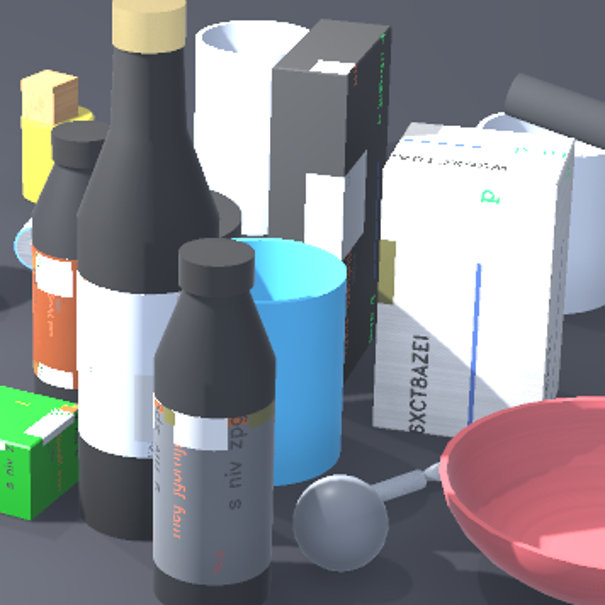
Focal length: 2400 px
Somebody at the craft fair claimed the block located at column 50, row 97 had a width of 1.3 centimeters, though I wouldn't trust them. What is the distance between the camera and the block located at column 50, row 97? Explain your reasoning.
Real size ≈ 3.1 cm
Endpoints: (22, 97), (77, 97)
Size in pixels = 77 − 22 = 55 px
Depth = focal length × real size ÷ size in pixels = 2400 × 3.1 ÷ 55 = 135.3 cm
